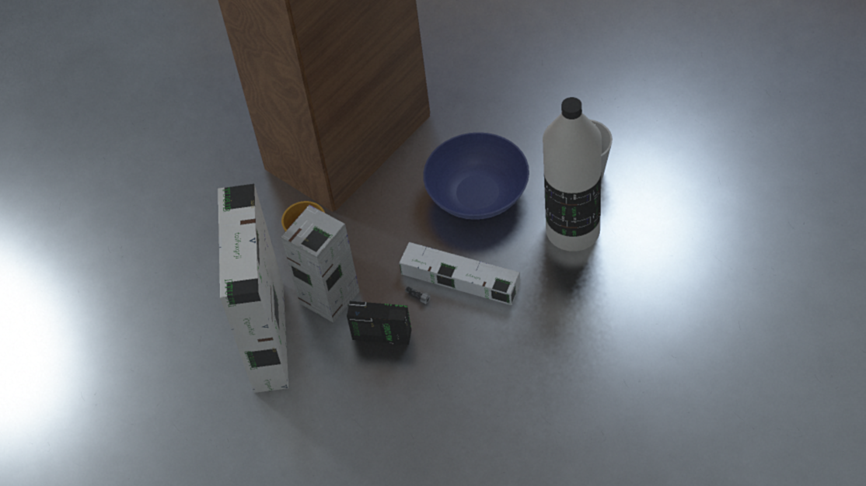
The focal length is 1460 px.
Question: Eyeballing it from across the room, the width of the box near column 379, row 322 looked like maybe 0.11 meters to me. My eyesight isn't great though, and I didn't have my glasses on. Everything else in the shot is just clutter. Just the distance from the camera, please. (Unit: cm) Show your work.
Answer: Actual span ≈ 9.7 cm
Opposite edges: (348, 320), (410, 325)
Span in the image = √((410 − 348)² + (325 − 320)²) = 62 px
Depth = focal length × actual span ÷ span in the image = 1460 × 9.7 ÷ 62 = 228.4 cm
